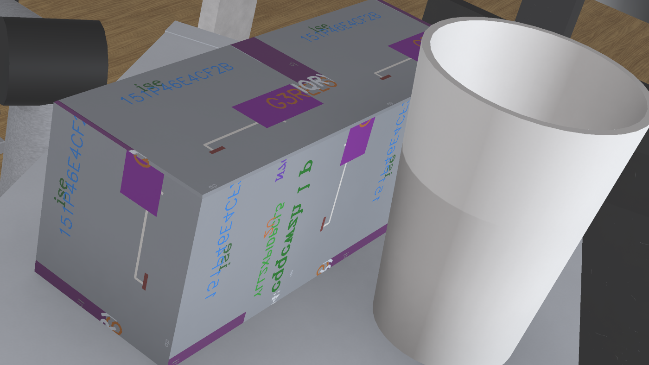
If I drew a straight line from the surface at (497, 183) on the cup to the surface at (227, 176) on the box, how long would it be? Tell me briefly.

Roughly 3.4in in a straight line.

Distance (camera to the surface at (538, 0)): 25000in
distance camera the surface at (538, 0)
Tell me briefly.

About 168.1in, going by the photo. Is 25000in a typo?

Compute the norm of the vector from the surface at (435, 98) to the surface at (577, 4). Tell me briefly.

Around 159.8in.

